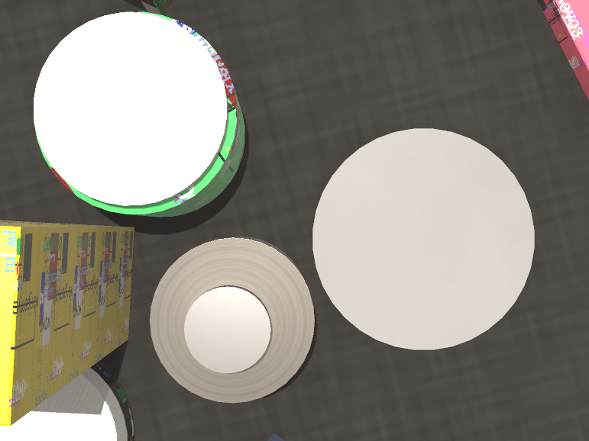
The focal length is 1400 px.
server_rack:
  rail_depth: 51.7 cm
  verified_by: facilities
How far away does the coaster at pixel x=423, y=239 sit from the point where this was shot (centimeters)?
approximately 63.8 cm
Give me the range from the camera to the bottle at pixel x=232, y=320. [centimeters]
approximately 48.3 cm
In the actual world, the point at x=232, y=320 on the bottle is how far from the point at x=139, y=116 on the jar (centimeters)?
approximately 8 cm
